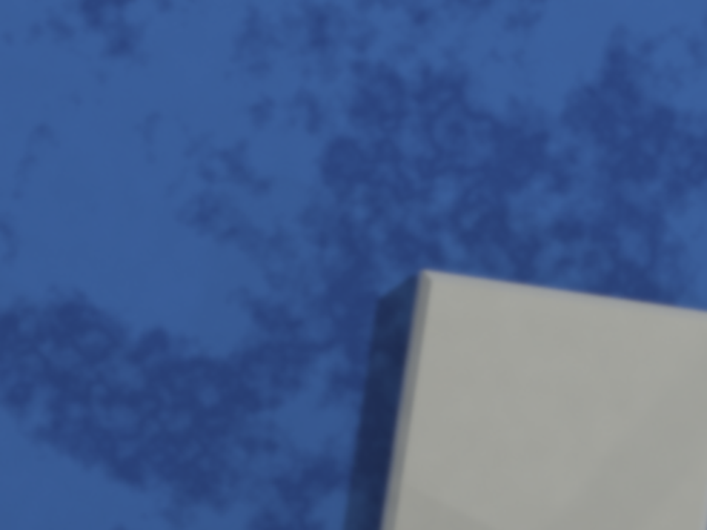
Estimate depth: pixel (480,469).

68.3 cm.

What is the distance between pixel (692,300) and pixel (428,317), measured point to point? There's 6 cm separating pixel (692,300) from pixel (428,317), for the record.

6 cm.

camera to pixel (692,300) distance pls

70.1 cm.

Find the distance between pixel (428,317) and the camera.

68.3 cm.

